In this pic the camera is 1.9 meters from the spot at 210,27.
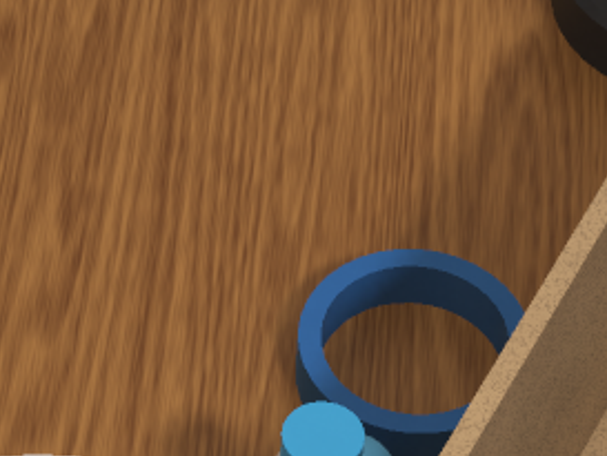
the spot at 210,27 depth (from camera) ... 1.9 meters
